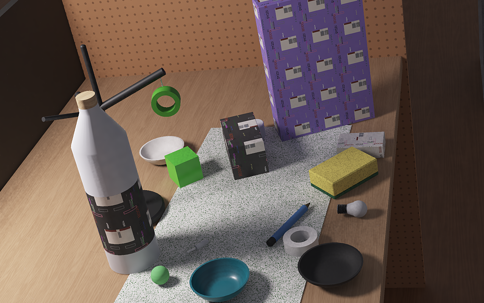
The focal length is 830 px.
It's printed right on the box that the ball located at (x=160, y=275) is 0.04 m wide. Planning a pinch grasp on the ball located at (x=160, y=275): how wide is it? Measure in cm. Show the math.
Physical size = 4.0 cm (from the question)
Answer: 4.0 cm
